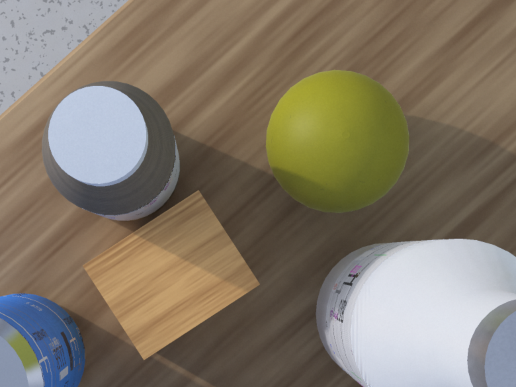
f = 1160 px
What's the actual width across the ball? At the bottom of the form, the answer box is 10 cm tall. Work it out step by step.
Distance from the camera ≈ 45.1 cm
Edge pixels: (266, 141), (409, 141)
Span in the image = 409 - 266 = 143 px
True span = distance from the camera · span in the image / focal length = 45.1 · 143 / 1160 = 5.6 cm
